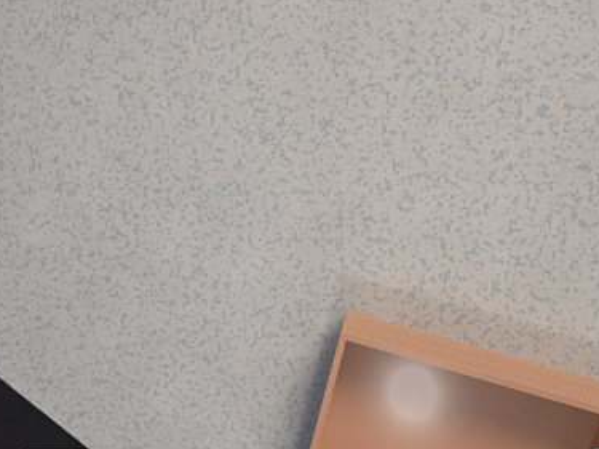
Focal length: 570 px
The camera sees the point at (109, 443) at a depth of 40 centimeters.
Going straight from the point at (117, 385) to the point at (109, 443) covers 4.6 centimeters.
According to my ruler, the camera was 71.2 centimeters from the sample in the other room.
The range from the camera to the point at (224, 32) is 35 centimeters.
